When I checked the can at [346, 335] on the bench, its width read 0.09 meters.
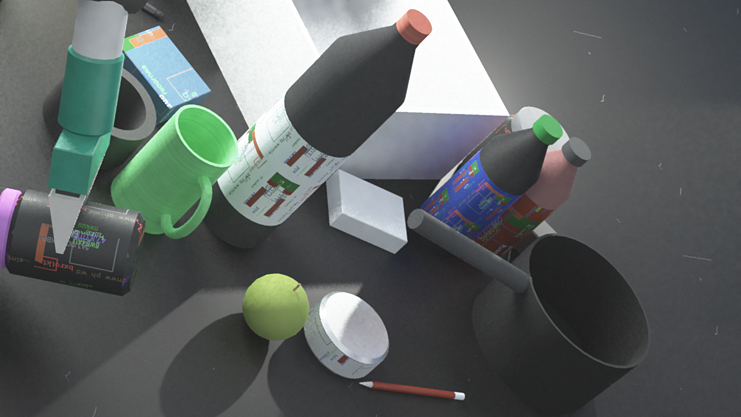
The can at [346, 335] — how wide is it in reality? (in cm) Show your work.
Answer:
Real size ~ 9.0 cm, as given
So the width is 9.0 cm.
